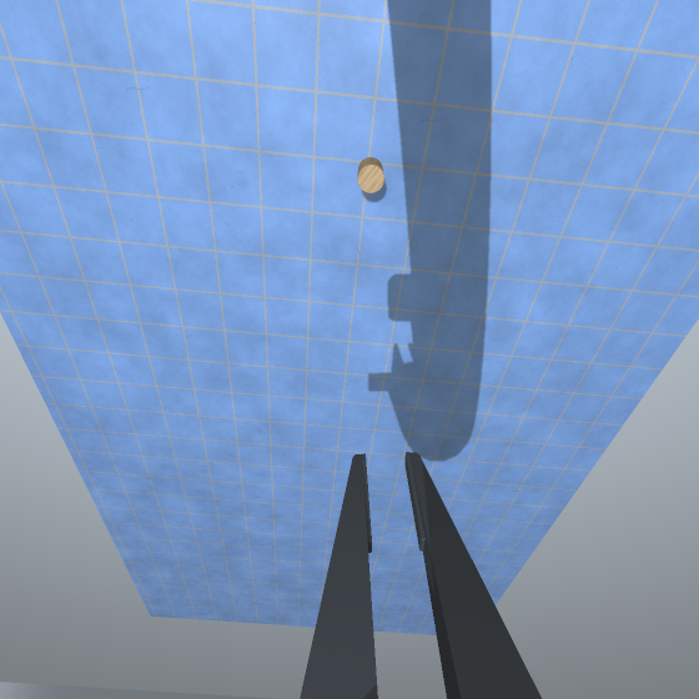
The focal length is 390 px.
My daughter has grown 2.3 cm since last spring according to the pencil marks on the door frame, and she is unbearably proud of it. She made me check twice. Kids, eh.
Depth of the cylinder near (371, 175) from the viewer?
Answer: about 33.5 cm
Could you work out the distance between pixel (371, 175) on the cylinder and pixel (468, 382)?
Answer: about 29.4 cm
